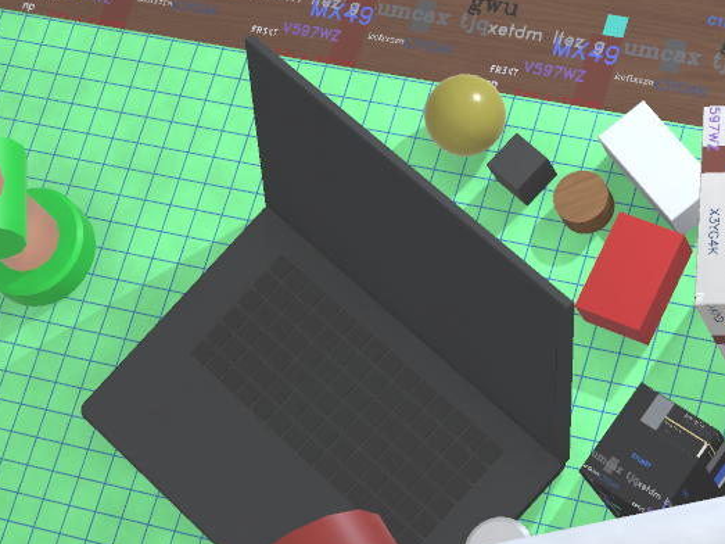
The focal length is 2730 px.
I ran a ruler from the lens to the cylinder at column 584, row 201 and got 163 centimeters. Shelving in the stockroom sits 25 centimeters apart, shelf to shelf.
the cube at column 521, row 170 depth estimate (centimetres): 164
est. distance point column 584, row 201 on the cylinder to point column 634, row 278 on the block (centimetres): 6
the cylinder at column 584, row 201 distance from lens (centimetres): 163
